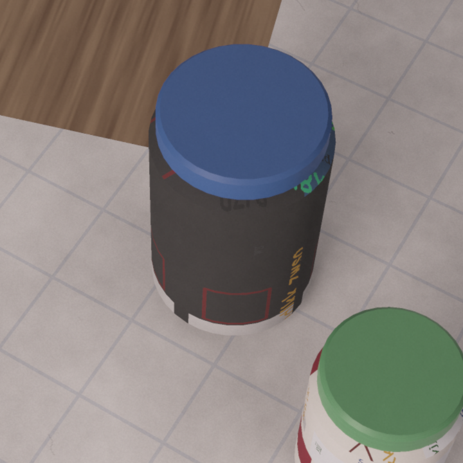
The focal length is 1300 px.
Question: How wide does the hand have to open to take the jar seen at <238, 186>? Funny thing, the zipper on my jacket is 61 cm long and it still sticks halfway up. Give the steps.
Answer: Depth ≈ 59.5 cm
Edges: (150, 189), (327, 189)
Size in the image = 327 - 150 = 177 px
Real size = depth × size in the image / focal length = 59.5 × 177 / 1300 = 8.1 cm
